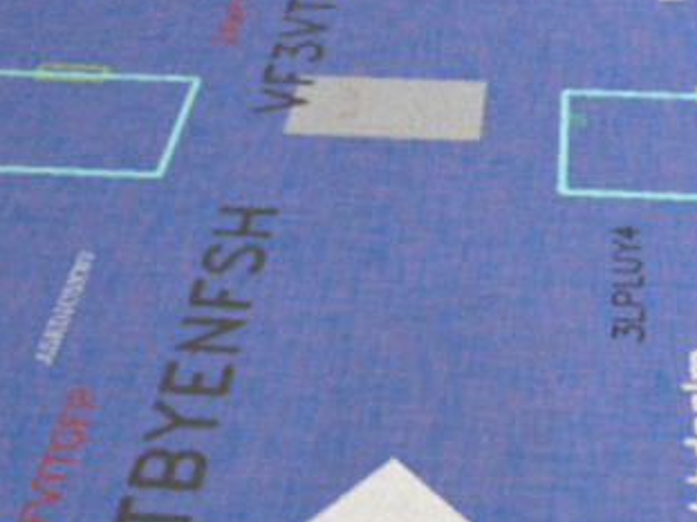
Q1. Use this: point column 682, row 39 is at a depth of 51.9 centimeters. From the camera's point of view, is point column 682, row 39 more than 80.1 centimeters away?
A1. Nope.

